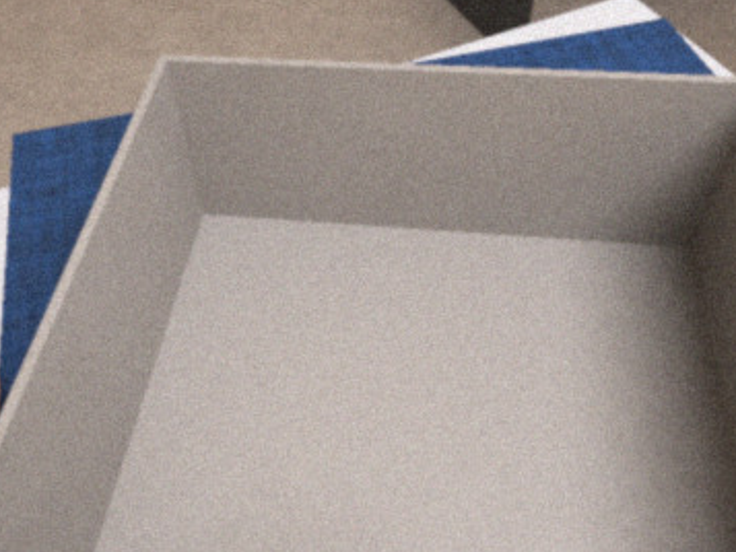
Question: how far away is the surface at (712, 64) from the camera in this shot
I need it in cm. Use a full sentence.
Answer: Along the camera's viewing axis, the surface at (712, 64) is 40.4 cm out.

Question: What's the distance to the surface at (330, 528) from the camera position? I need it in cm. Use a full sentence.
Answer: The range from the camera to the surface at (330, 528) is 25.3 cm.

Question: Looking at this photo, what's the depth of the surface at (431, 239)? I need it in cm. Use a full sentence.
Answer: The surface at (431, 239) is at a depth of 32.8 cm.

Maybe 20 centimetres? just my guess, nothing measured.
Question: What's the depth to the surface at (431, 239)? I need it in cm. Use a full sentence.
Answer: The distance from the camera to the surface at (431, 239) is 32.8 cm.

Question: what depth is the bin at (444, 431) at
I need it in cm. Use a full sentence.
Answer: The distance between the lens and the bin at (444, 431) is 27.5 cm.

